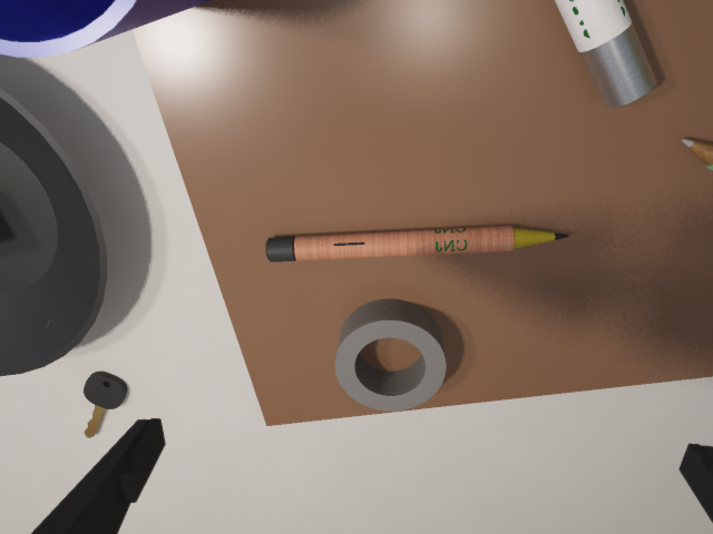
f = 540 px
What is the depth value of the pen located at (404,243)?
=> Approx. 223 millimeters.
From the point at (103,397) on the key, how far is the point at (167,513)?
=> Approx. 91 millimeters.
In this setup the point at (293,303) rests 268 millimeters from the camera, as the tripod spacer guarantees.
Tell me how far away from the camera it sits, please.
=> 268 millimeters.
